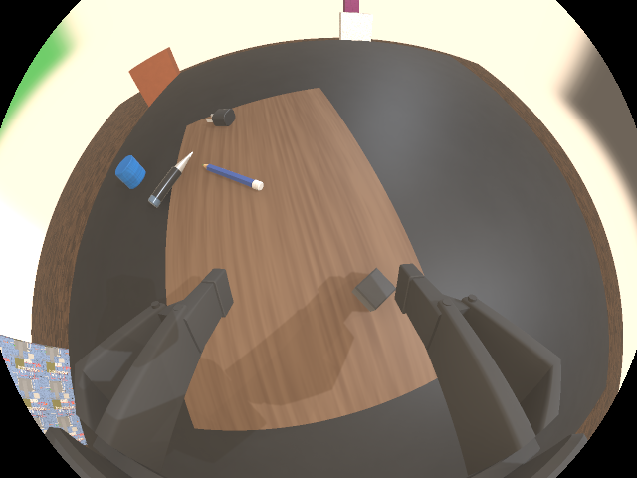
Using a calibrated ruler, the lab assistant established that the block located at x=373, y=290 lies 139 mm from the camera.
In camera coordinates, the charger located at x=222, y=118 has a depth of 237 mm.
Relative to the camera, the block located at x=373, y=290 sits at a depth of 139 mm.
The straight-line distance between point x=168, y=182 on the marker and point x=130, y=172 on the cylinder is 92 mm.
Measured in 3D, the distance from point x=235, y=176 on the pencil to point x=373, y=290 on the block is 173 mm.
